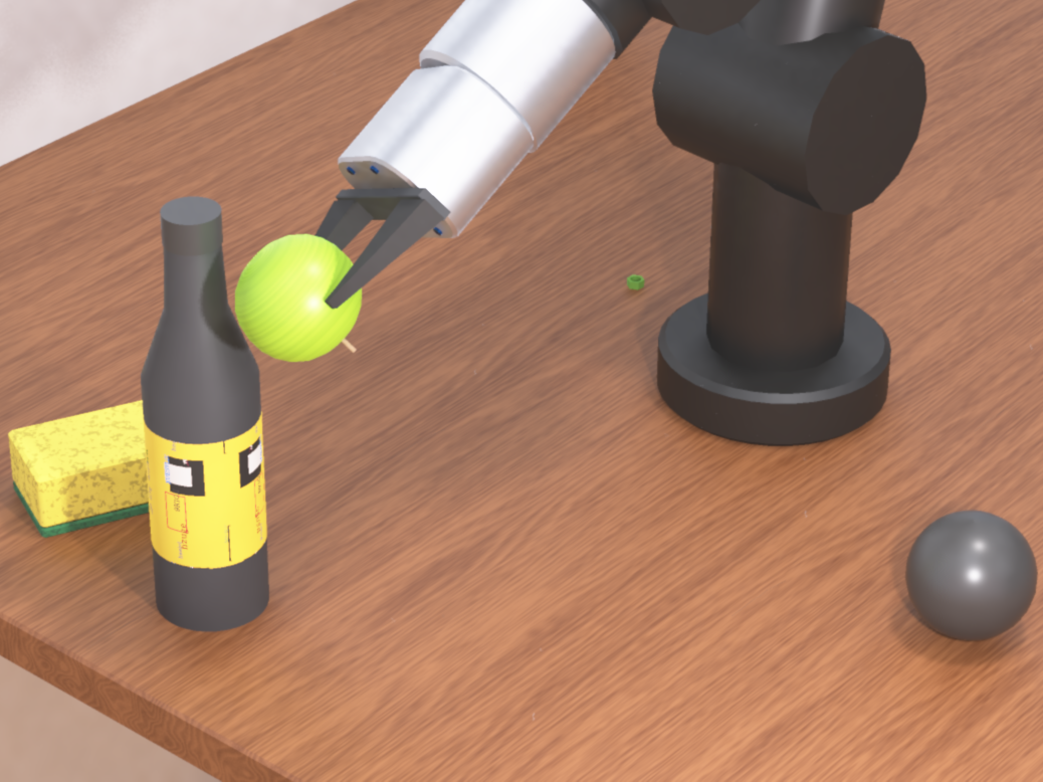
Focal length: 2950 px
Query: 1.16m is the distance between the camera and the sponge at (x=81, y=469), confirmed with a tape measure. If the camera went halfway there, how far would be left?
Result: 0.58m
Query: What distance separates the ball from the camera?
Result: 1.07m
